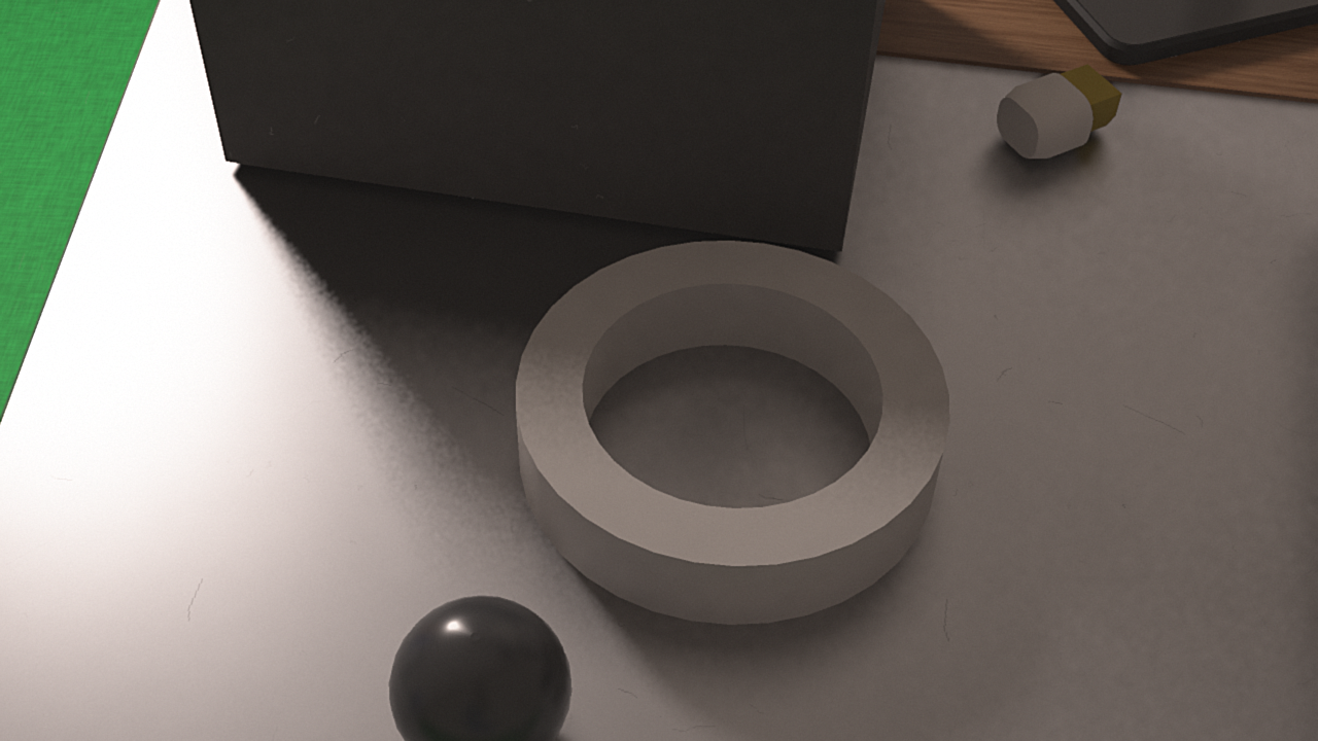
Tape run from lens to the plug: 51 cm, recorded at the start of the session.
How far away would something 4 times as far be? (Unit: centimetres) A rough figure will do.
204 cm
